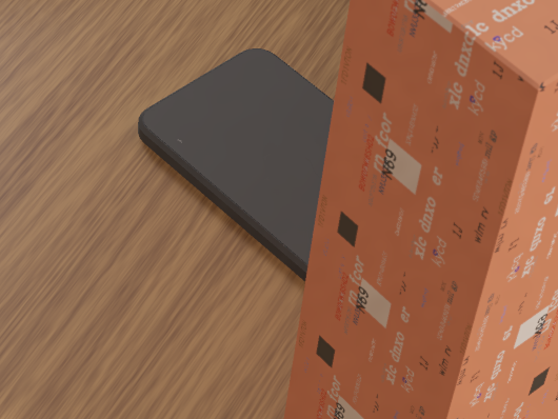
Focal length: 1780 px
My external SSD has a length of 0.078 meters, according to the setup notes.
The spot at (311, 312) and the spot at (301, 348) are 0.02 meters apart.
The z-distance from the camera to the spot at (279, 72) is 0.704 meters.
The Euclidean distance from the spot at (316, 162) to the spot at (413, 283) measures 0.198 meters.
